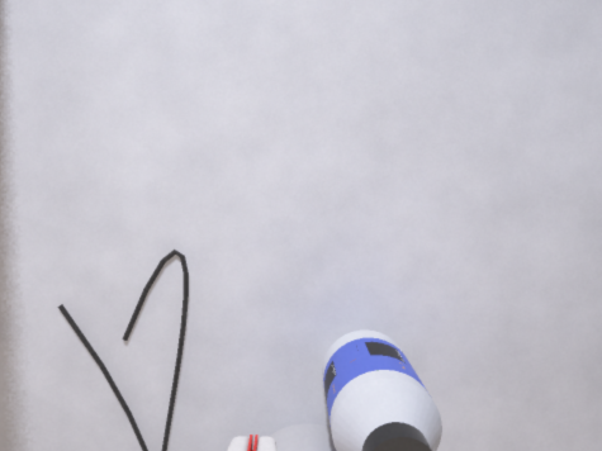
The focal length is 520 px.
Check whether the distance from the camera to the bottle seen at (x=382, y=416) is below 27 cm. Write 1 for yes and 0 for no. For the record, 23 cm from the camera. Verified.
1

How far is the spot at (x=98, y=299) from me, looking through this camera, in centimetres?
31.4

